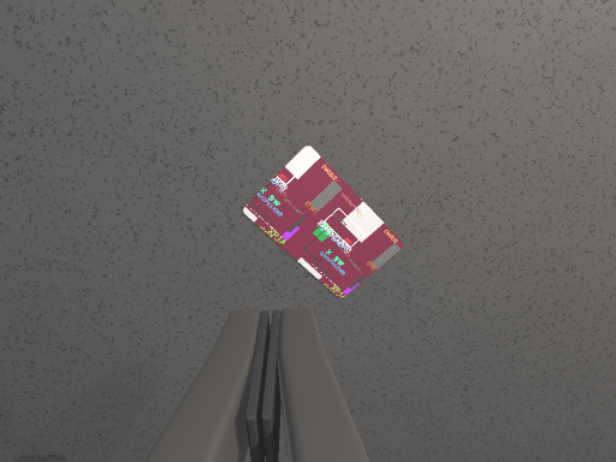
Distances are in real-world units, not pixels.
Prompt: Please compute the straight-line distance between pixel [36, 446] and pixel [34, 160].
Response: 221 mm

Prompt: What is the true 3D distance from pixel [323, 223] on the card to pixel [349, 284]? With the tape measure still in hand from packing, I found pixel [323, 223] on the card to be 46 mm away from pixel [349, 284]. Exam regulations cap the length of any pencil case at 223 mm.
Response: 46 mm

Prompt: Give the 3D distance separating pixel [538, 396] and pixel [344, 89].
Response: 272 mm

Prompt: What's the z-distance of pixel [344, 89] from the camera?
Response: 187 mm

